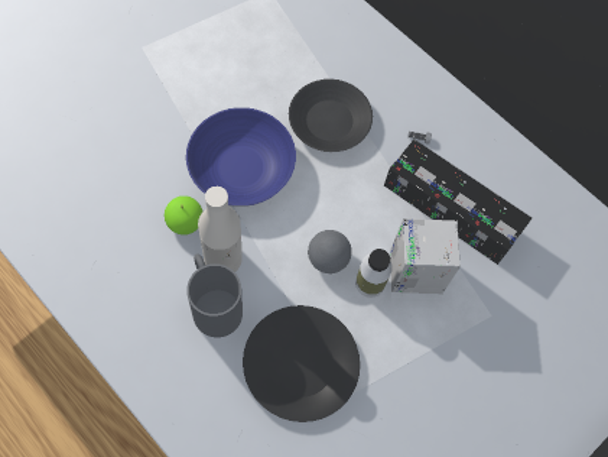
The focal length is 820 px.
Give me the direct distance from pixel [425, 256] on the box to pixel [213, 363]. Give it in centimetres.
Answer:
Roughly 34.8 cm.
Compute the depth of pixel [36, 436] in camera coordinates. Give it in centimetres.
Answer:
Its depth is about 185.5 cm.
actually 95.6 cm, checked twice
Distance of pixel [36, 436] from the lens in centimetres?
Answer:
95.6 cm from the camera.
